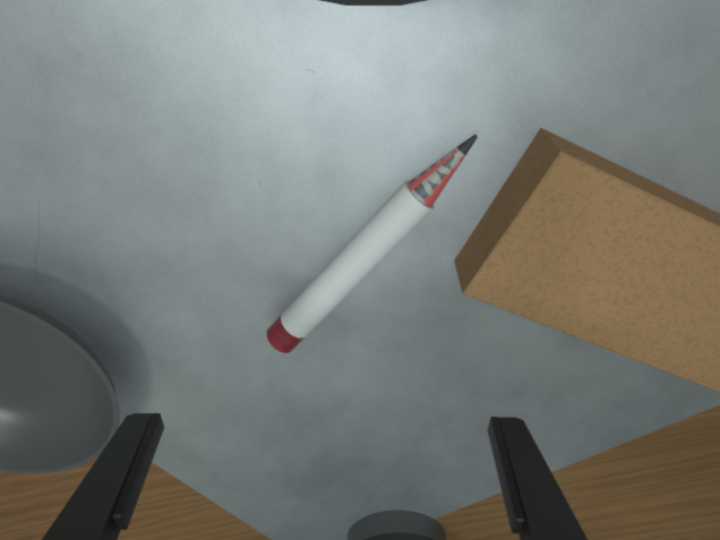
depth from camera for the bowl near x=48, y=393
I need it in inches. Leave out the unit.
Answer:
10.9
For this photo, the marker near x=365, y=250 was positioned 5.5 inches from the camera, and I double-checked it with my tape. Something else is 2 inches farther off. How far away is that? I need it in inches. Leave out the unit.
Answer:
7.5
